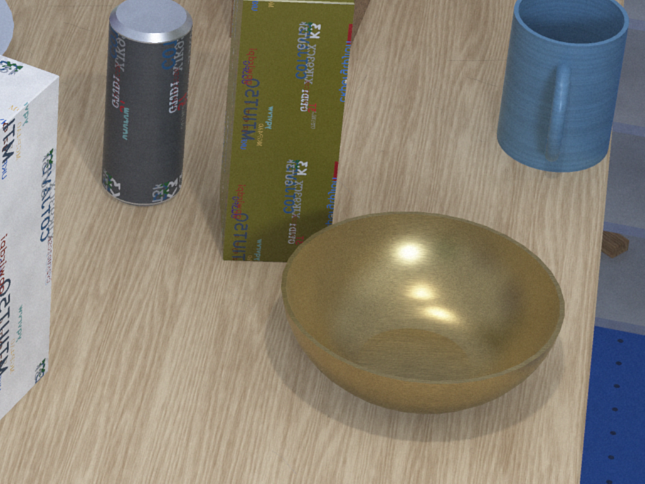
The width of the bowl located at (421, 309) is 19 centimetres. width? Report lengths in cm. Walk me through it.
Real size = 19.0 cm (your figure)
Answer: 19.0 cm
